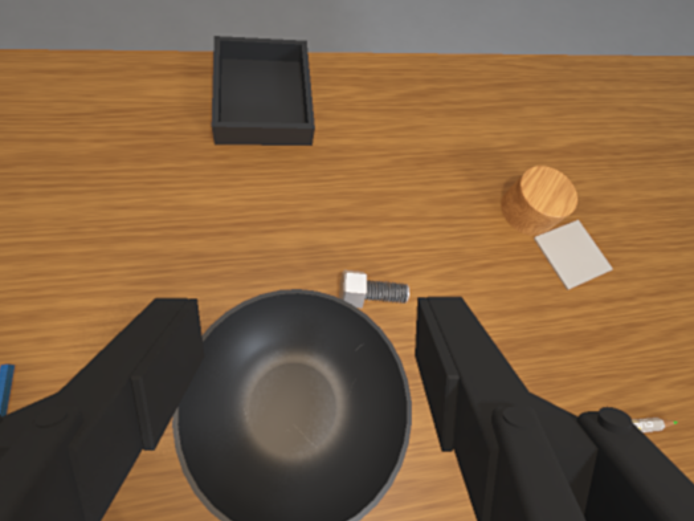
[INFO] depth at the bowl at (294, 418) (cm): 29.9
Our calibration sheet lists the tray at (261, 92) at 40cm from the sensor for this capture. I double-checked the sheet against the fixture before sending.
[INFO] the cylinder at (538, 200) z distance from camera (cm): 36.4
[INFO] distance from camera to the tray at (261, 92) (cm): 40
